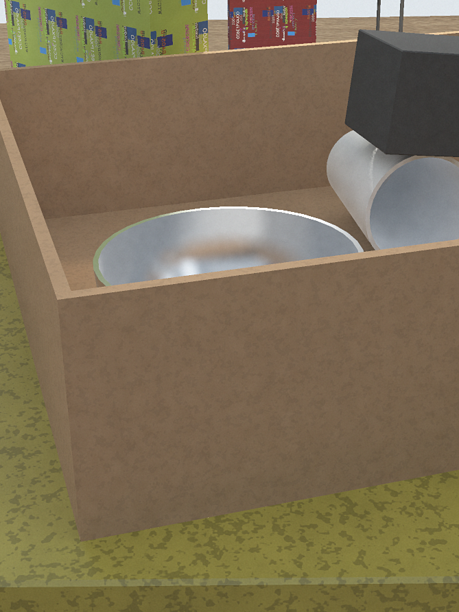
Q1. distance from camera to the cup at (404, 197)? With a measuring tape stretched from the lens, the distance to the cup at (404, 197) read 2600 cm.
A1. That 2600 cm doesn't fit this picture. I'd estimate 79.2 cm.

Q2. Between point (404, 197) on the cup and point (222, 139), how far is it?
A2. 15.1 cm.

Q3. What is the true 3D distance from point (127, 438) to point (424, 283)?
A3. 14.6 cm.

